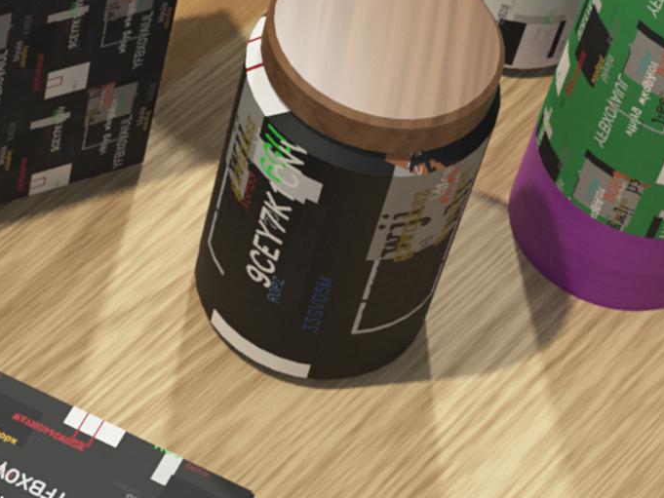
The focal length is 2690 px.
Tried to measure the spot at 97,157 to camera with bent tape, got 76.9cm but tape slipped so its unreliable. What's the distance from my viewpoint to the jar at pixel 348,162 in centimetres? In camera coordinates, the jar at pixel 348,162 has a depth of 79cm.
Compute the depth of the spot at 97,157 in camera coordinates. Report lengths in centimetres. The camera sees the spot at 97,157 at a depth of 90.5cm.
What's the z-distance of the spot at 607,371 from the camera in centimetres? The depth of the spot at 607,371 is 90.3cm.
